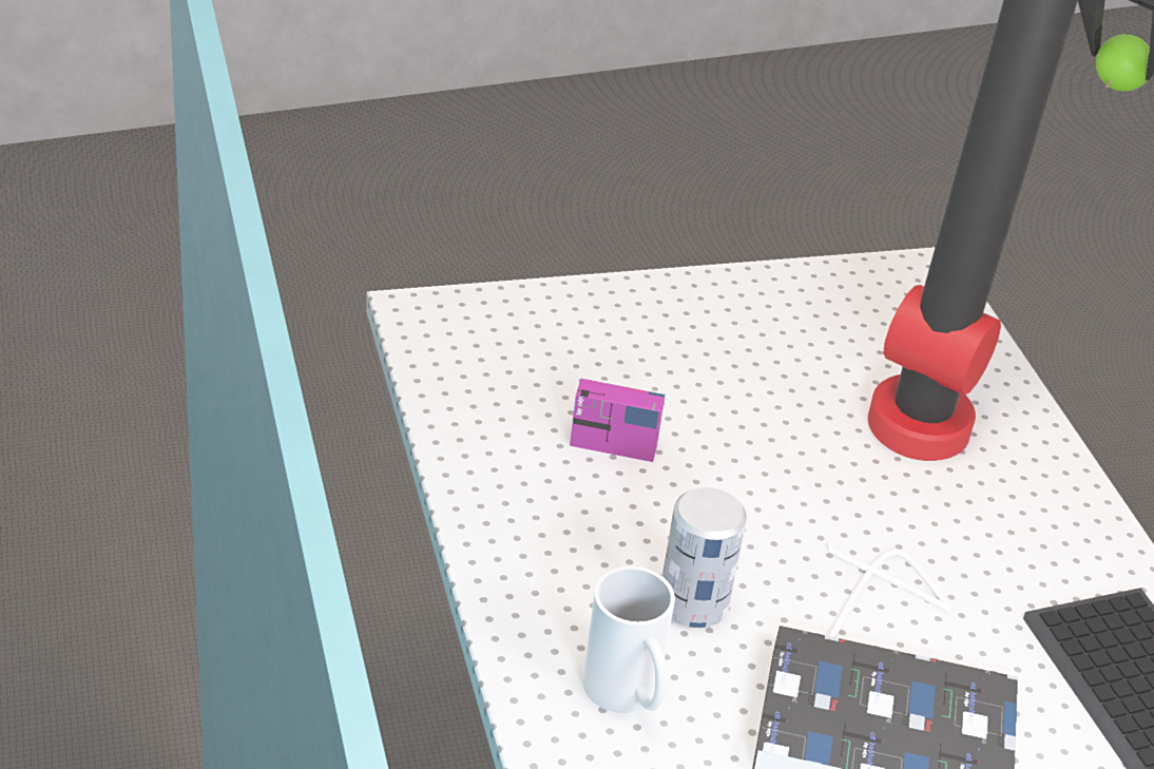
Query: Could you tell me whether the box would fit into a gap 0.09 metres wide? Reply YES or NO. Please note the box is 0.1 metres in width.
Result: NO.
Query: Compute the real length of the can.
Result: 0.15 metres.
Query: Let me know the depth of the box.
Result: Depth: 2.19 metres.
